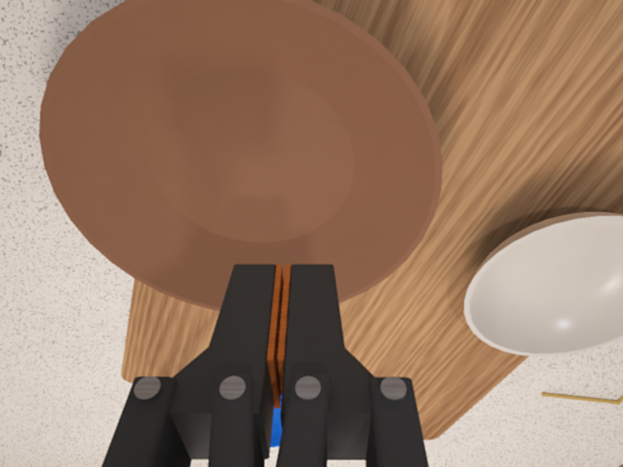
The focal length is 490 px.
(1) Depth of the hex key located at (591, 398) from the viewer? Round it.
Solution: 38 cm
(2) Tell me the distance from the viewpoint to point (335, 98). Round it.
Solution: 21 cm
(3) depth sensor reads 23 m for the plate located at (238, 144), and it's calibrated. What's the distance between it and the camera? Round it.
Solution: 23 m can't be right. It looks like about 23 cm.
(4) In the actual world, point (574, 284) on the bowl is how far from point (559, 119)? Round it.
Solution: 11 cm
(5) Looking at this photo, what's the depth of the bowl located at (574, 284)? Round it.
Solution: 29 cm
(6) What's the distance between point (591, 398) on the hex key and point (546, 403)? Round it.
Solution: 3 cm
